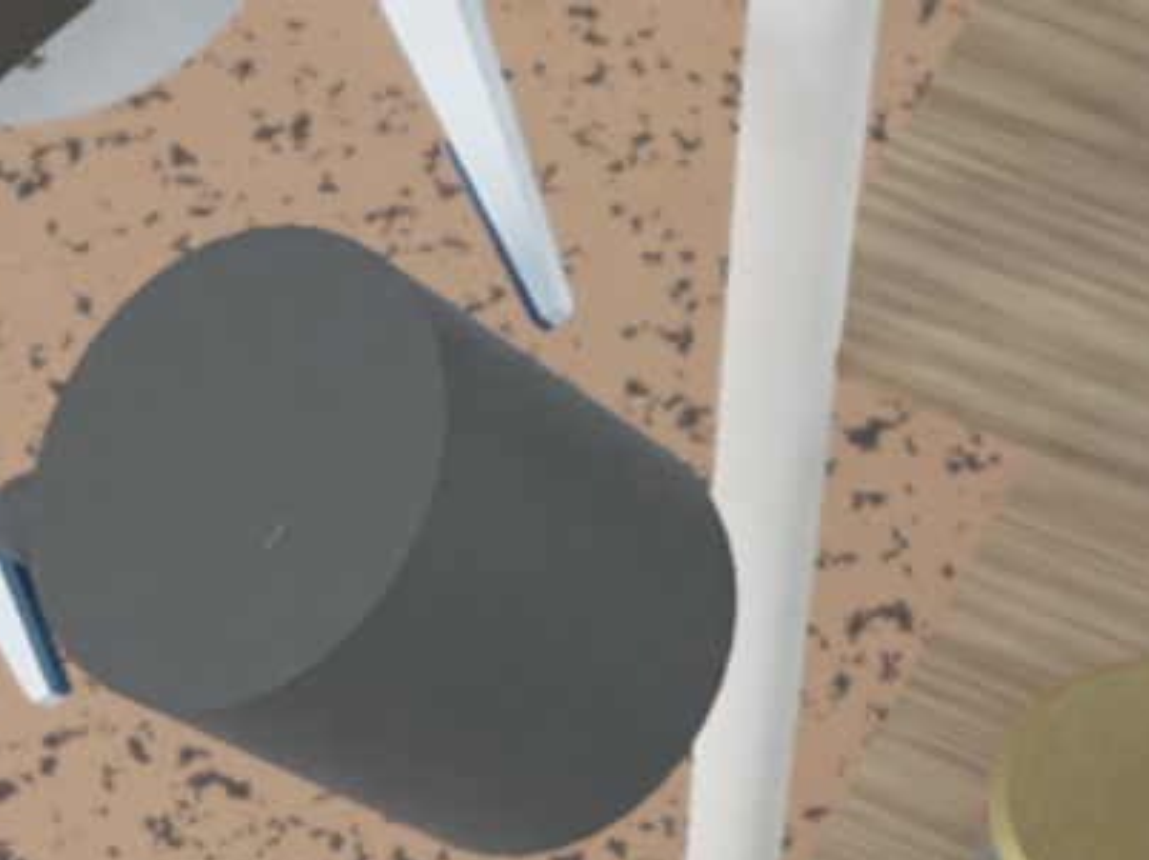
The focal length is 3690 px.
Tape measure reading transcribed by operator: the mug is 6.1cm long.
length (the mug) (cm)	6.1
